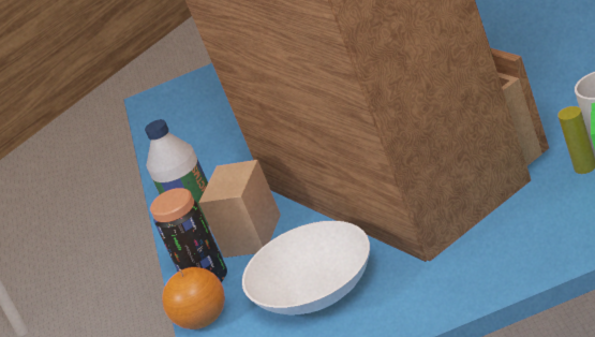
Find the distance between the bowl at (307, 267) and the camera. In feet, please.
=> 6.2
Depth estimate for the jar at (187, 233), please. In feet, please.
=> 6.2
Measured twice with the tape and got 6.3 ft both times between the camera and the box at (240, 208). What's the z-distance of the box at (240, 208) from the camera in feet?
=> 6.3
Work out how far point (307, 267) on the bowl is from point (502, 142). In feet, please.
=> 1
